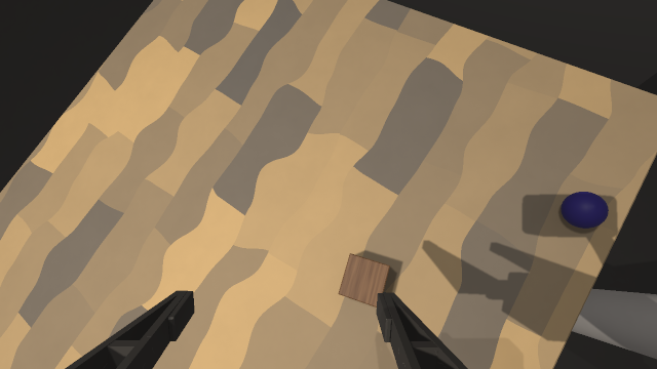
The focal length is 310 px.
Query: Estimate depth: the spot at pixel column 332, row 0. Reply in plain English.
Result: Around 497 millimeters.
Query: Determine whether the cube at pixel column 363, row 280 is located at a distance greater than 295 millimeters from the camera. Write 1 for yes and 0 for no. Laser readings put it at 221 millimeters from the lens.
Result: 0
